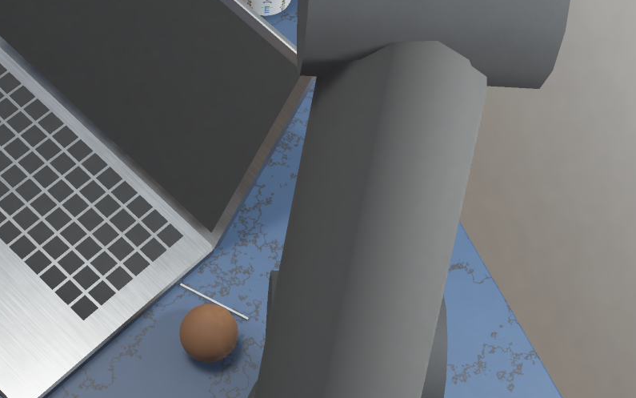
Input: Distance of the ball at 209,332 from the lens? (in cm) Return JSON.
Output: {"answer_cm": 95}
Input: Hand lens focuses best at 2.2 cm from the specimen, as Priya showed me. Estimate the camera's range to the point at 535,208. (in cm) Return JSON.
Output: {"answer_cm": 156.6}
